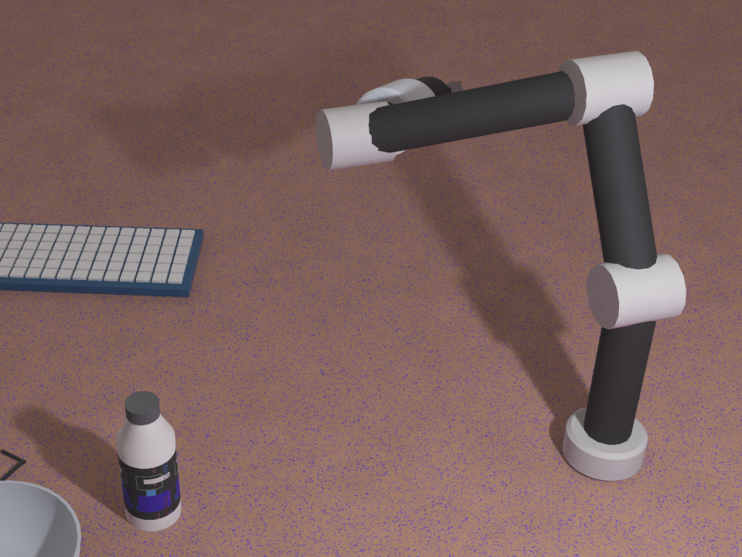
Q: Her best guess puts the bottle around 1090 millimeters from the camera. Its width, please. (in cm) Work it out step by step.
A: Distance ≈ 101.5 cm
Edge pixels: (119, 464), (176, 457)
Apparent size = sqrt((176 - 119)^2 + (464 - 457)^2) = 57 px
Focal length ≈ 1150 px
Physical size = distance * apparent size / focal length = 101.5 * 57 / 1150 = 5.0 cm
